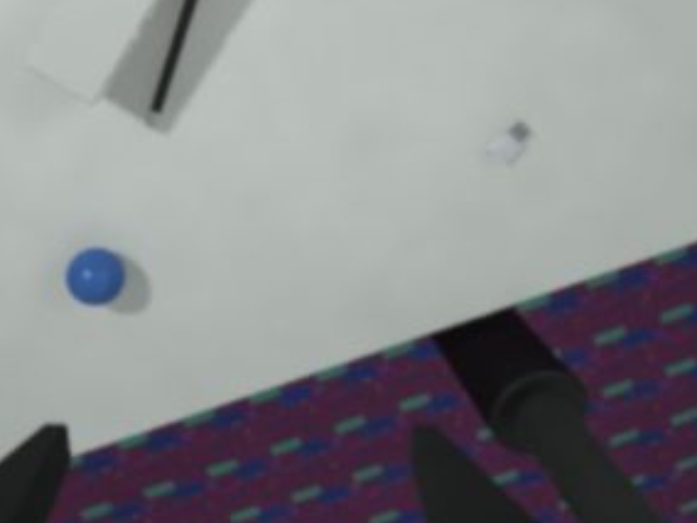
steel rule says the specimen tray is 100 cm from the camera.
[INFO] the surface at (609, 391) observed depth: 175 cm
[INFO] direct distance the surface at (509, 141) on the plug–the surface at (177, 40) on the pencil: 25 cm
